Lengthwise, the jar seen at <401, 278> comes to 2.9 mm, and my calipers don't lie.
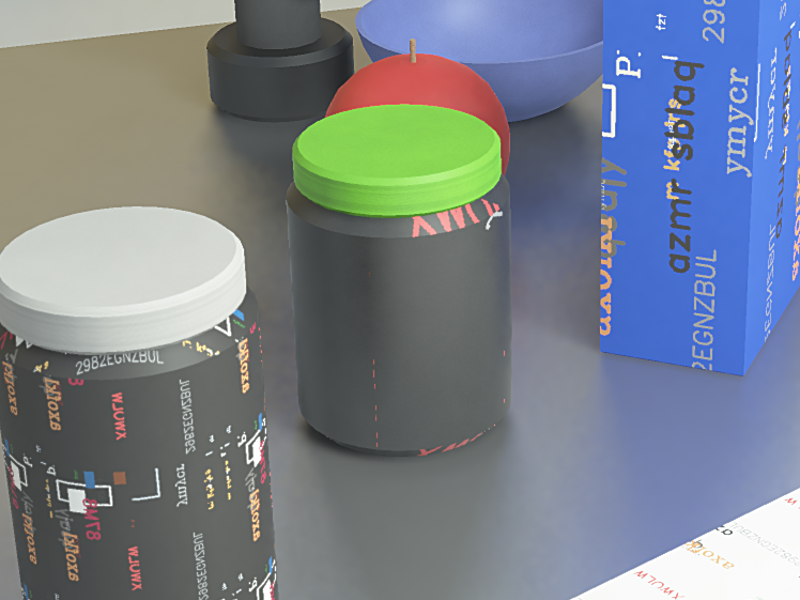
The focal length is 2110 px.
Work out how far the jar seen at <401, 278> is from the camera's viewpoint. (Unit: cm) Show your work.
2.9 mm can't be right, so I'll go by the picture.
Physical span ≈ 12.9 cm
Endpoints: (395, 105), (403, 455)
Span in the image = √((403 - 395)² + (455 - 105)²) = 350 px
Distance = focal length · physical span / span in the image = 2110 · 12.9 / 350 = 77.8 cm
